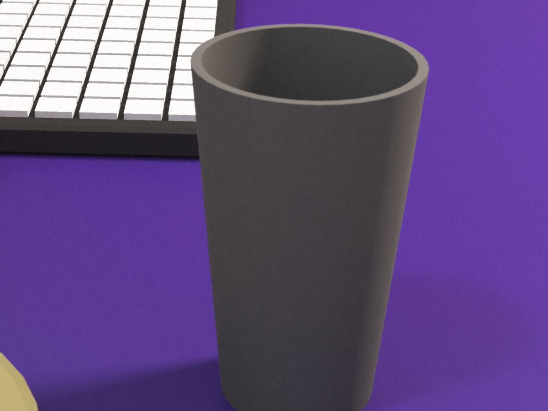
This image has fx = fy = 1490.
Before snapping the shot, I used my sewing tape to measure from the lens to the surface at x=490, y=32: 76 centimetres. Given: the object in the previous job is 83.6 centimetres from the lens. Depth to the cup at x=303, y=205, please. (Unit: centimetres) 39.1 centimetres
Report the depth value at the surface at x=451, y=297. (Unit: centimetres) 50.3 centimetres
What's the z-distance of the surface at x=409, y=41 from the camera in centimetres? 74.3 centimetres
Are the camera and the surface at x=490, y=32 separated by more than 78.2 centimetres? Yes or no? no
